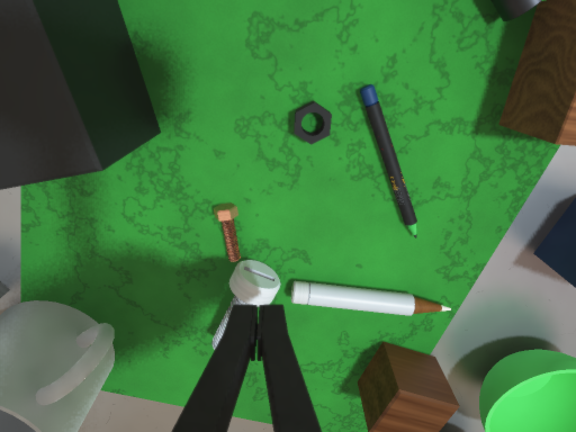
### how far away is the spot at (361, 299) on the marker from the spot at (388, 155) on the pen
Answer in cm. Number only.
9.6

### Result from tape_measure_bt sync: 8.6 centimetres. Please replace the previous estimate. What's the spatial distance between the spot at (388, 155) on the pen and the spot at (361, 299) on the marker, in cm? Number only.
8.6

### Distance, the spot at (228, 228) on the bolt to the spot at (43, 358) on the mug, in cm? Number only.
12.2

